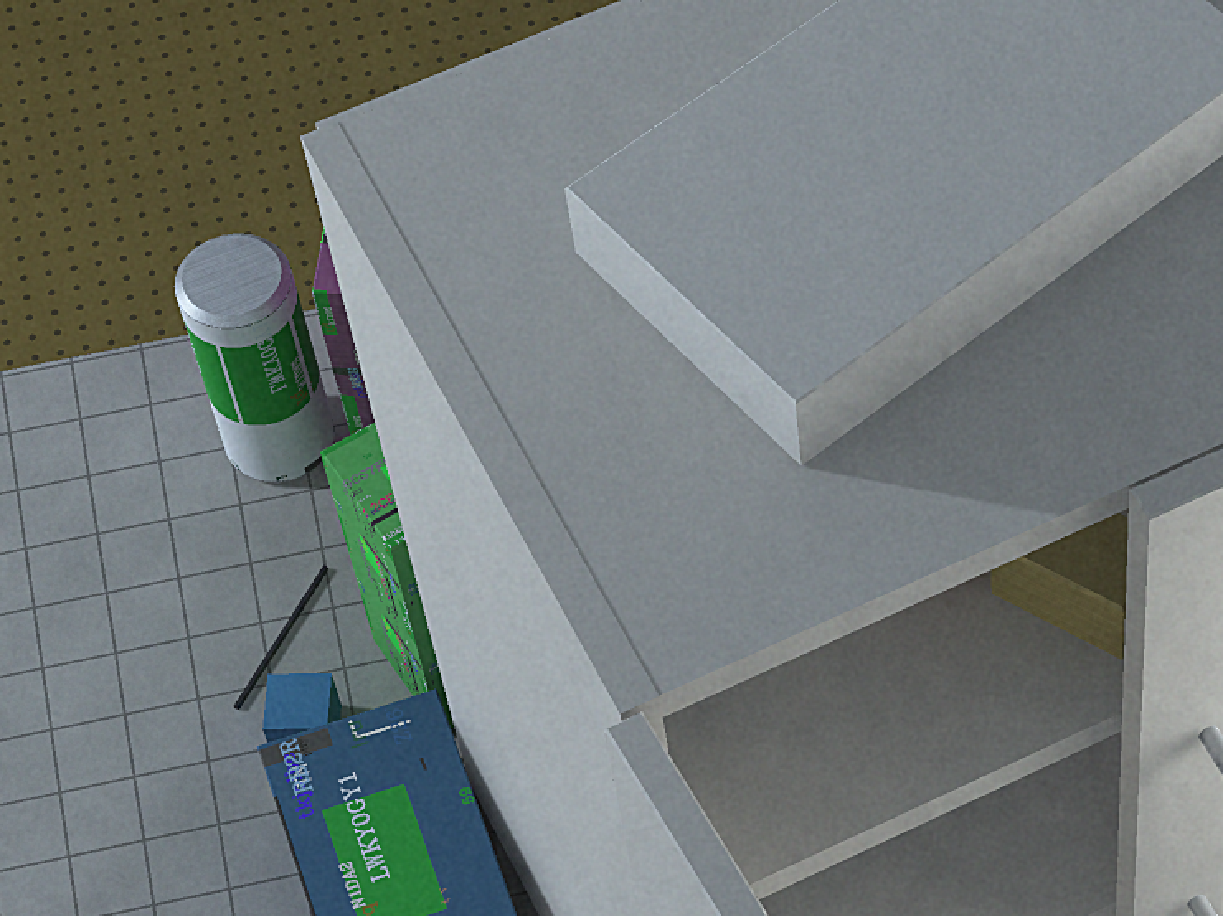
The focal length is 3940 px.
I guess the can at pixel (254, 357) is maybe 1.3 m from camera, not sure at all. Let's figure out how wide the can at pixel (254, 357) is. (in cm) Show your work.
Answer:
Depth ≈ 181.7 cm
Opposite edges: (201, 374), (310, 341)
Size in the image = √((310 - 201)² + (374 - 341)²) = 114 px
Actual size = depth × size in the image / focal length = 181.7 × 114 / 3940 = 5.3 cm
